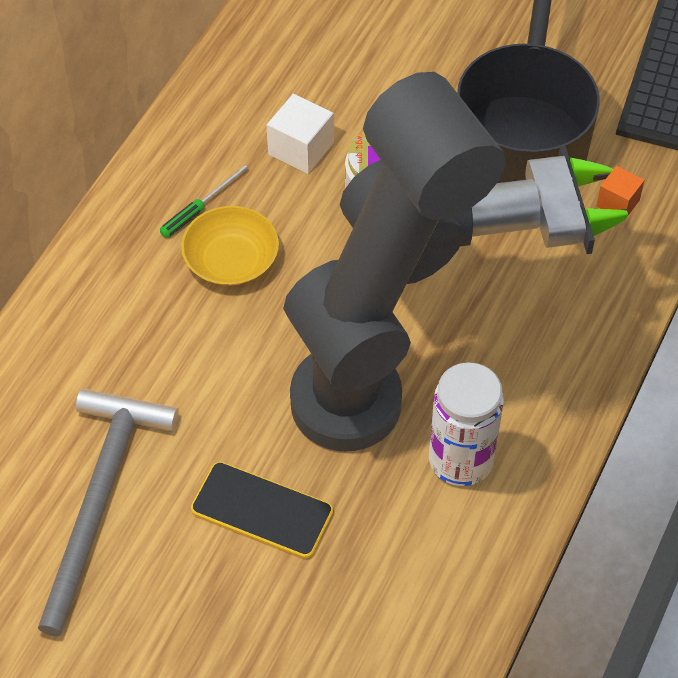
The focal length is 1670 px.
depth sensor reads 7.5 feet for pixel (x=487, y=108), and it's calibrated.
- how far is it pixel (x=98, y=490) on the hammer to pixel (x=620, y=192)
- 2.3 feet
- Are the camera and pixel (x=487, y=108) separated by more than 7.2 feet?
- yes
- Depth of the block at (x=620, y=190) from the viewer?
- 6.4 feet
